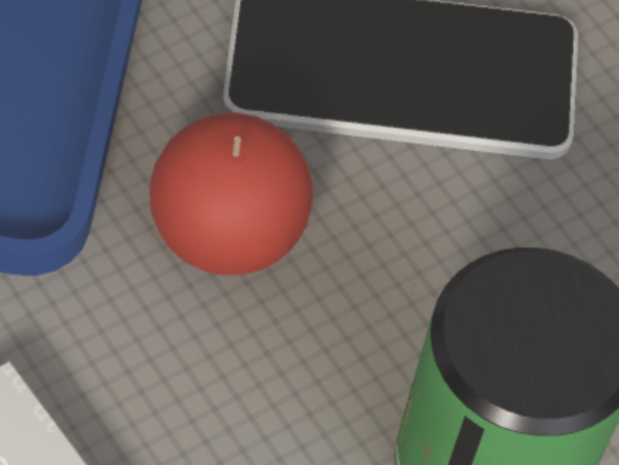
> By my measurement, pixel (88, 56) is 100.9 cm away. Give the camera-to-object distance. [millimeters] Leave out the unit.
1009
